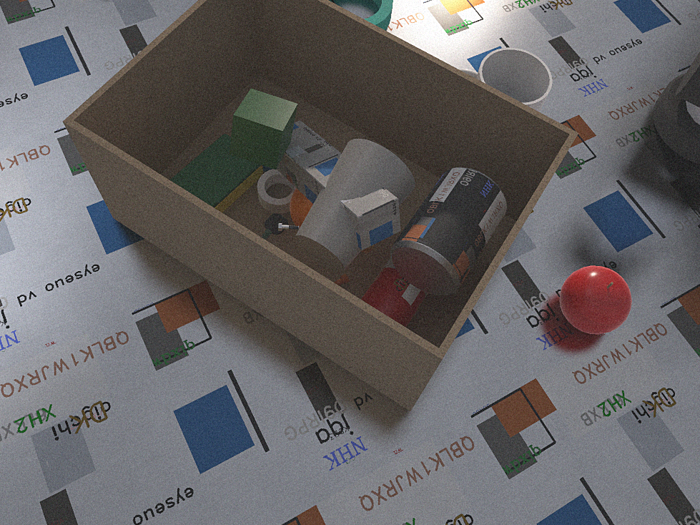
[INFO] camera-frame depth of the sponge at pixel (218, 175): 28 inches.
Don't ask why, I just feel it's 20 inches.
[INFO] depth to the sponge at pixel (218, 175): 28 inches.
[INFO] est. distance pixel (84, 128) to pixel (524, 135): 16 inches.
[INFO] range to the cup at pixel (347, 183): 23 inches.
